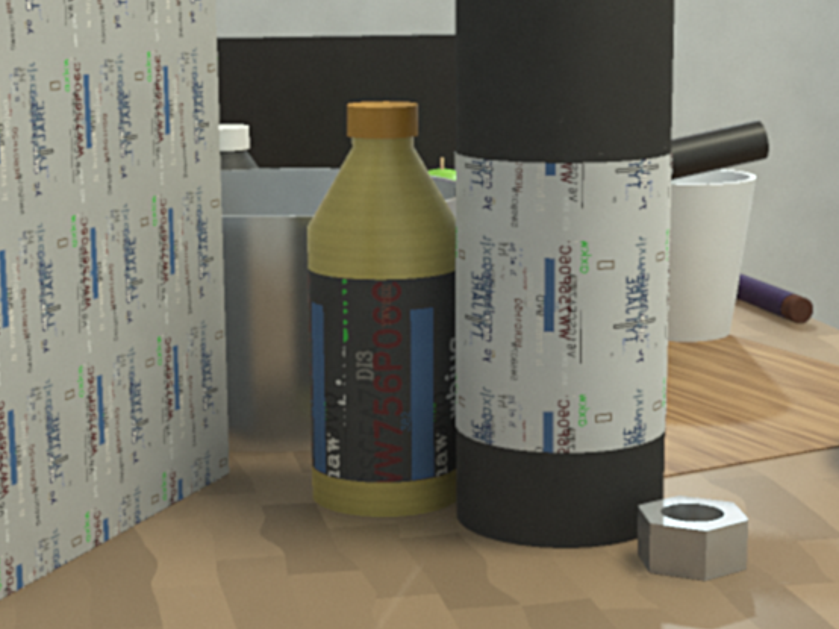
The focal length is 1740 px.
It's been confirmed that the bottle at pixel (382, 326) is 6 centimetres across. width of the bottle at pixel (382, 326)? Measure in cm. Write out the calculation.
Actual size = 6.0 cm (your figure)
There's nothing to calculate: the width is 6.0 cm.
